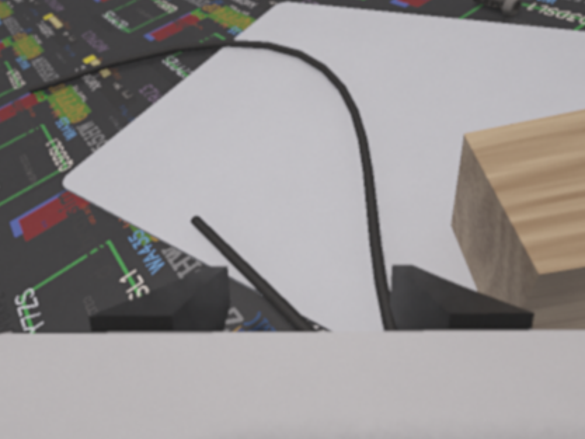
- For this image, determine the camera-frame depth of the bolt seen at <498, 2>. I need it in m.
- The camera is 0.269 m from the bolt seen at <498, 2>.
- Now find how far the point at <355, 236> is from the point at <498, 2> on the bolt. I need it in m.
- I get 0.205 m.
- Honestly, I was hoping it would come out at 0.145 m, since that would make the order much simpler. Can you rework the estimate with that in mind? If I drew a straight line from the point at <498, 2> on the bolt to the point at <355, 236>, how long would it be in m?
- I get 0.205 m.
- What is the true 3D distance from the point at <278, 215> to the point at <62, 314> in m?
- About 0.108 m, straight-line.
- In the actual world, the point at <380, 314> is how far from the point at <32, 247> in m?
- The distance is about 0.187 m.
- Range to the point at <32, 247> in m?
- It's about 0.222 m away.
